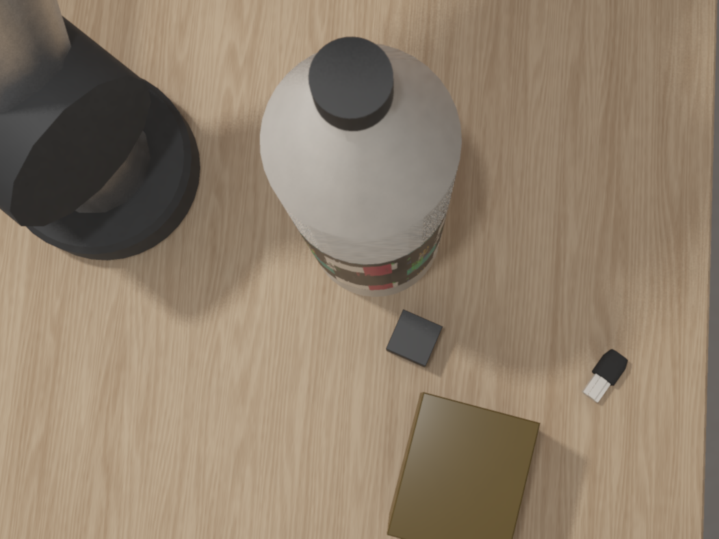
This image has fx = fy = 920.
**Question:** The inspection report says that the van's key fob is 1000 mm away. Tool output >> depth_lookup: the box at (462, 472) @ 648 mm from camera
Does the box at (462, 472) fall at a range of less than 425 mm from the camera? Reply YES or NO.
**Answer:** NO

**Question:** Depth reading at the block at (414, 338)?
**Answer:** ~746 mm

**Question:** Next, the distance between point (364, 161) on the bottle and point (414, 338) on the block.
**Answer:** ~318 mm

